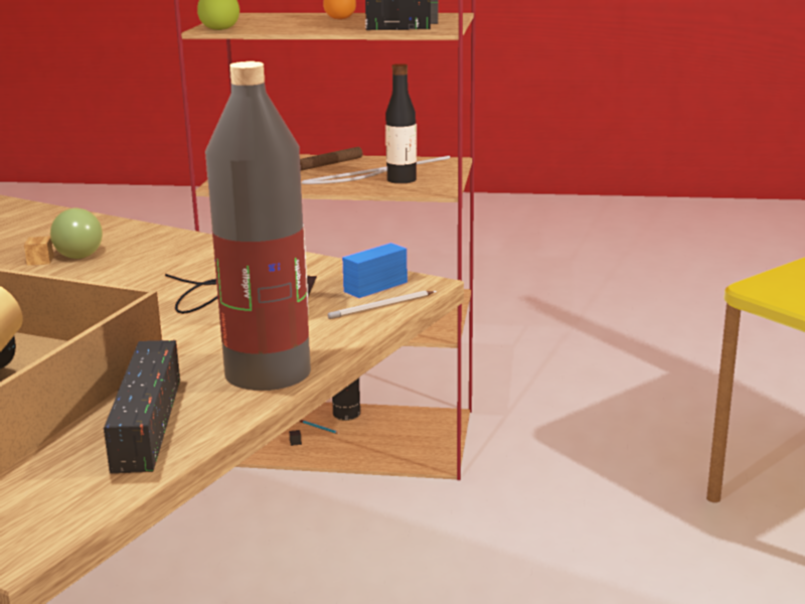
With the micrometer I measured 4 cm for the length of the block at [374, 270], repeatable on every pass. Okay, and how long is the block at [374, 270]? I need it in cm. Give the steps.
Physical size = 4.0 cm (from the question)
So the length is 4.0 cm.
